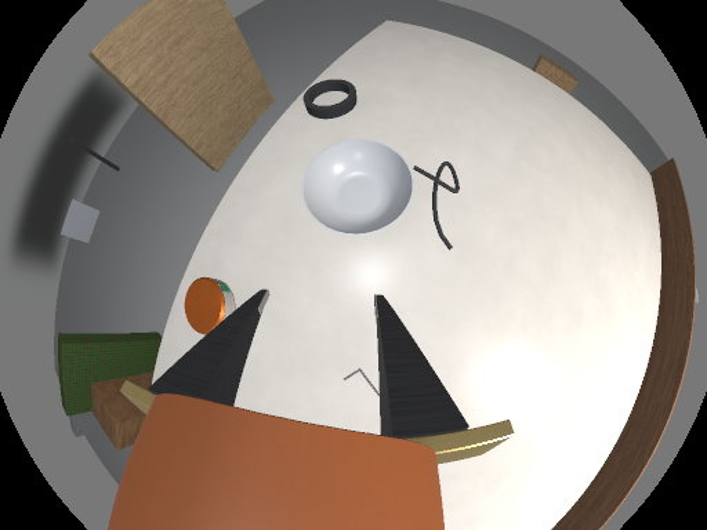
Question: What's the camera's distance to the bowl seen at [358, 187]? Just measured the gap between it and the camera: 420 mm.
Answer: The bowl seen at [358, 187] is at a depth of 420 mm.

